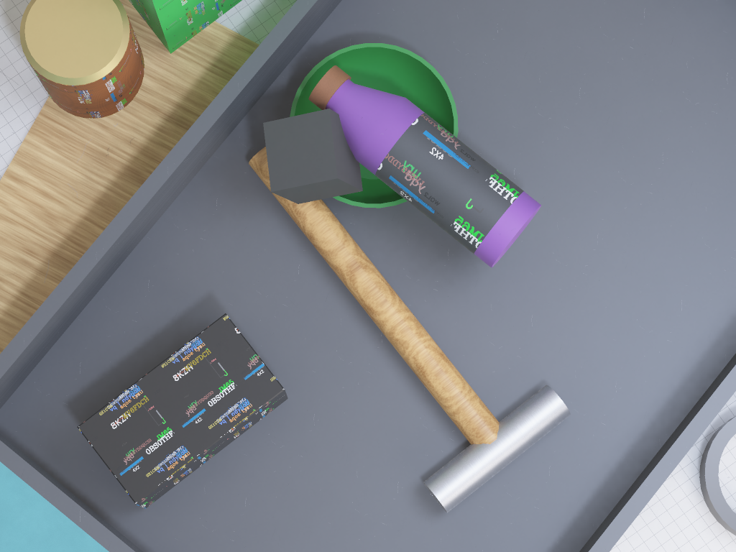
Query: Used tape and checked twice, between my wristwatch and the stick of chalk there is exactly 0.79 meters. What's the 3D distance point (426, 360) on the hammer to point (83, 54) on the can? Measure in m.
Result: Taking depth into account, point (426, 360) on the hammer and point (83, 54) on the can are 0.31 meters apart.
